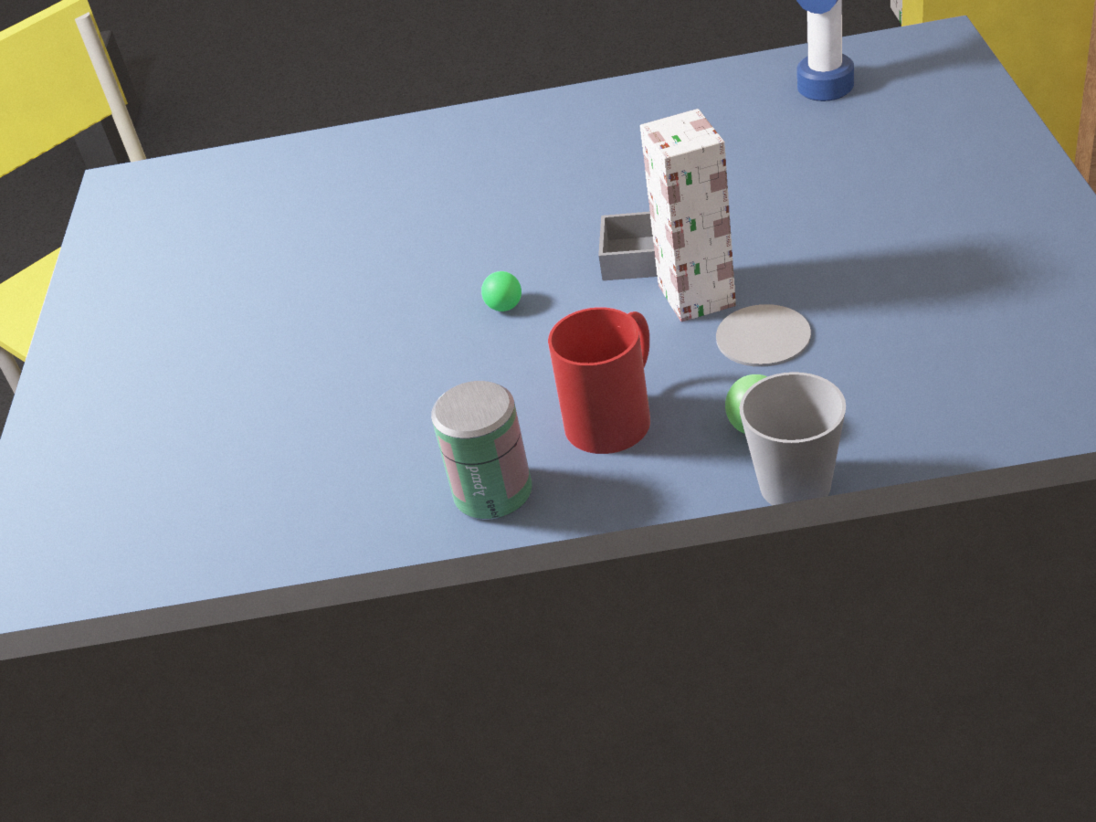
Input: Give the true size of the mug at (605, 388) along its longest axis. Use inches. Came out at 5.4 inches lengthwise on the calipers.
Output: It's 5.4 inches long.
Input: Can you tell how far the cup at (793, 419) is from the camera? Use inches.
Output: It's 48.2 inches away.
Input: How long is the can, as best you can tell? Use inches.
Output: It's 4.9 inches long.
